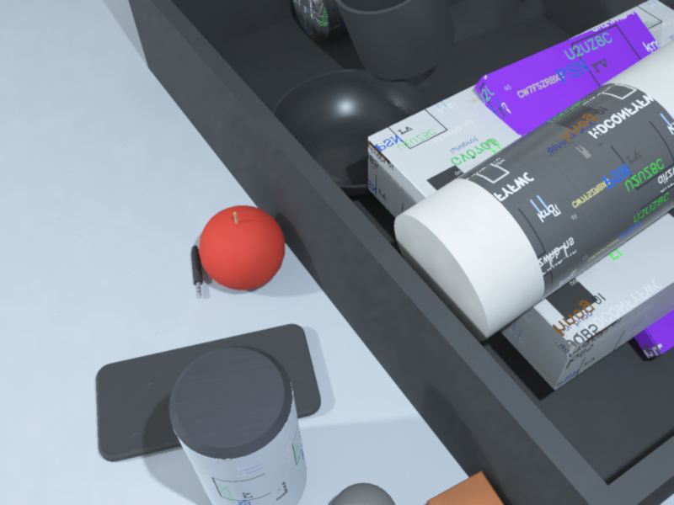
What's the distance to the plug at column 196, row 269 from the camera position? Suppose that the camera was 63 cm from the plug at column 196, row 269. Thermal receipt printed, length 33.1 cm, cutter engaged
63 cm.
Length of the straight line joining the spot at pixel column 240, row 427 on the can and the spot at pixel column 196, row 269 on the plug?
25 cm.
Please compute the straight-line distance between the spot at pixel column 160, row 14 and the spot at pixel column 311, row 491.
44.2 cm.
